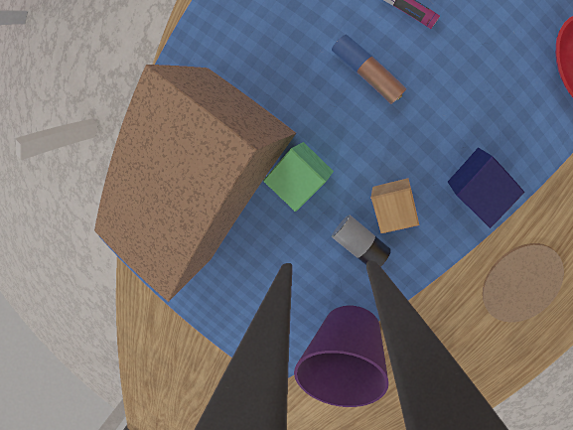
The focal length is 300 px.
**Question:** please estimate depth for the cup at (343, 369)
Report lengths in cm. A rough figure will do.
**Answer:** 30 centimetres

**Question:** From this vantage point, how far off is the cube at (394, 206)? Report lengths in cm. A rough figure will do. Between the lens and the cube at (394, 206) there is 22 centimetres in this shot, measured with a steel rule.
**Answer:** 22 centimetres

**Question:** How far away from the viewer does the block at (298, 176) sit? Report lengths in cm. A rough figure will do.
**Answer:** 23 centimetres

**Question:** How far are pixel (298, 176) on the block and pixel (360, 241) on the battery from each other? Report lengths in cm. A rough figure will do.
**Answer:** 8 centimetres

